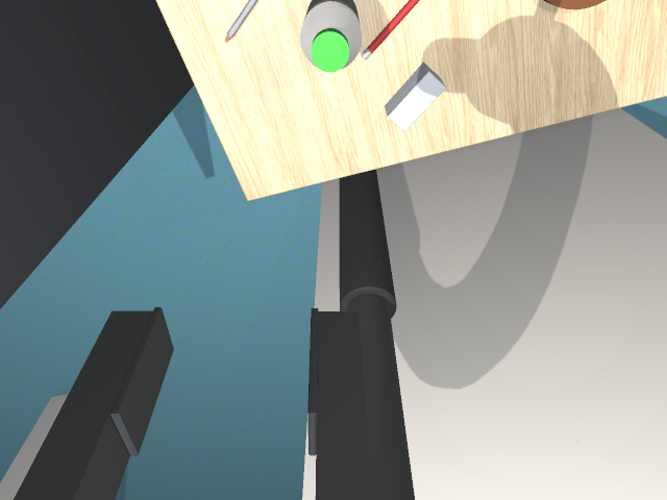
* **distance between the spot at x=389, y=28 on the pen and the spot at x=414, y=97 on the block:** 76 mm
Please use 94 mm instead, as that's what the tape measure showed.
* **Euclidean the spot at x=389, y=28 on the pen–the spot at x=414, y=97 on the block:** 94 mm
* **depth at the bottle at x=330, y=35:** 425 mm
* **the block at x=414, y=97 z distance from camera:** 606 mm
